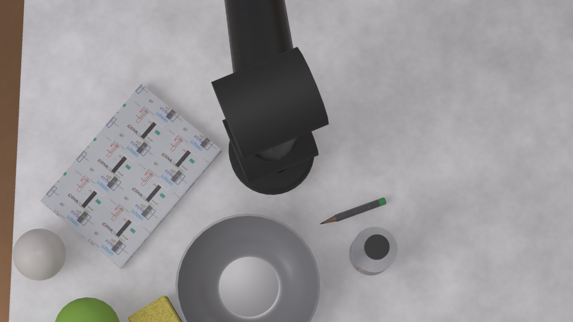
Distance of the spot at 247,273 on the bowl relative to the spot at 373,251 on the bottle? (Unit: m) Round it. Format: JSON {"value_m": 0.2}
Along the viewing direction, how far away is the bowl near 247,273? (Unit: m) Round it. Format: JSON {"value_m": 1.5}
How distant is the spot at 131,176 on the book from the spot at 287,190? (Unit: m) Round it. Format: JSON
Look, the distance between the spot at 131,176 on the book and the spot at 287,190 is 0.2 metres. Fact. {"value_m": 0.2}
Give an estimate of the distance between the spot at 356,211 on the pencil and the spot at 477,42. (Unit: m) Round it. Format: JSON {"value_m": 0.3}
